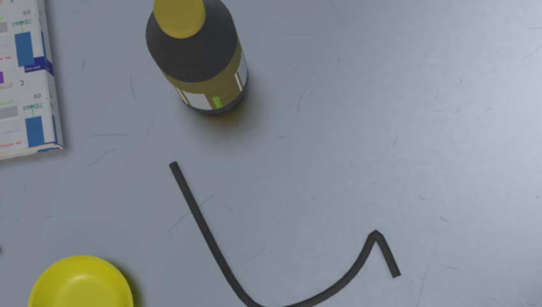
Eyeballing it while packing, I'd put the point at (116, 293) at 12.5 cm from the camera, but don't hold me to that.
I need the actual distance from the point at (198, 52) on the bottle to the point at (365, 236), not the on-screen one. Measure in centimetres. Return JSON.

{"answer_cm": 19.9}

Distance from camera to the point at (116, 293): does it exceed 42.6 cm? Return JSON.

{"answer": true}

